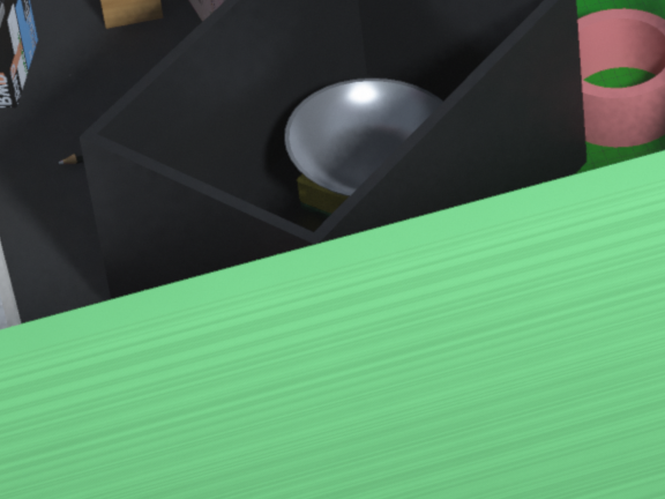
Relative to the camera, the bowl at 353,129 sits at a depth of 8.9 ft.
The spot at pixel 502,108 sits 8.5 ft from the camera.
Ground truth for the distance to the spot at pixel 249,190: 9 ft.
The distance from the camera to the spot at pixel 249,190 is 9 ft.
